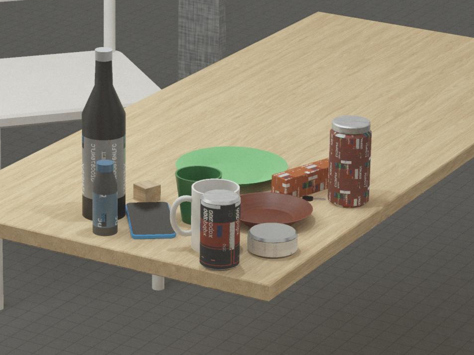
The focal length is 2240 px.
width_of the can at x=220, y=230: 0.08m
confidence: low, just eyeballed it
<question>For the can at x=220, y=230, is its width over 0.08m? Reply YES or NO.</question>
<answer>NO.</answer>
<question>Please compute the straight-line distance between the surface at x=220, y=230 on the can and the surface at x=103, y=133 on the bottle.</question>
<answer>0.31m.</answer>
